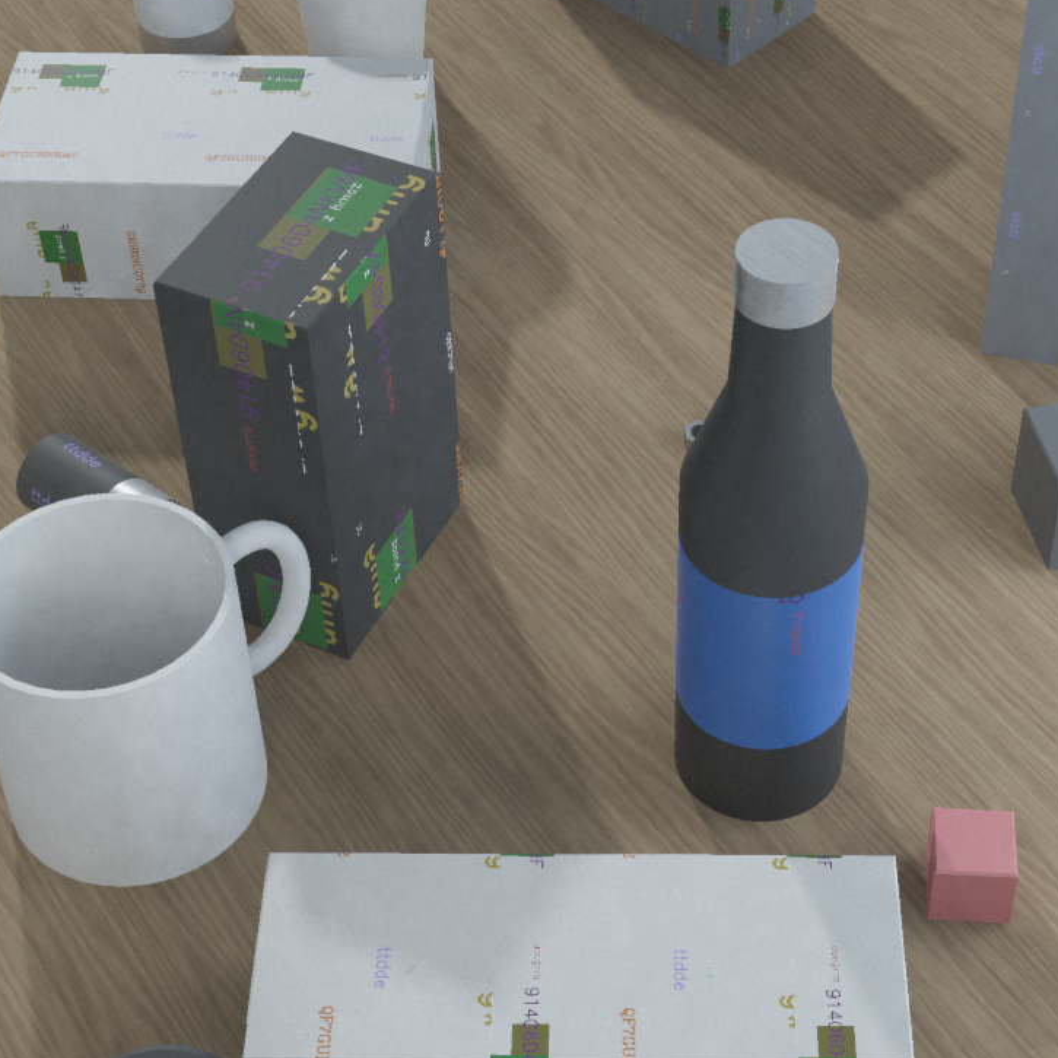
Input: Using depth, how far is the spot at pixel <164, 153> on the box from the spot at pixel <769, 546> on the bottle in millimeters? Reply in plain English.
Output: That's roughly 392 mm.
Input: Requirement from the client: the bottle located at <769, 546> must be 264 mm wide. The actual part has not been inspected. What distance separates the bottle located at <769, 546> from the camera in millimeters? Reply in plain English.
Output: The camera is 751 mm from the bottle located at <769, 546>.
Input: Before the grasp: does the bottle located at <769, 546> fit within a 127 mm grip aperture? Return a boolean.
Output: true
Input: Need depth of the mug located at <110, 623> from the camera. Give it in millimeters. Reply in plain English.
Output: 871 mm.
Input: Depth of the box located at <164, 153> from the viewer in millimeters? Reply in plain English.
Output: Looks like 1024 mm.
